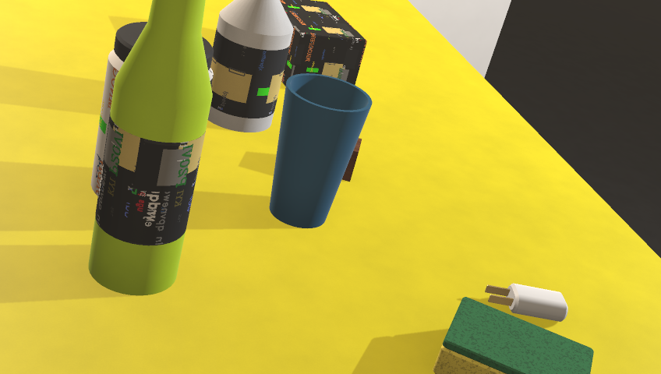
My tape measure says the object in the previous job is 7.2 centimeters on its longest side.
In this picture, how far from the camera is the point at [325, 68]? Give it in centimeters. About 97.5 centimeters.
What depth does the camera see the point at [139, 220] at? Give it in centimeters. Its depth is about 56.7 centimeters.
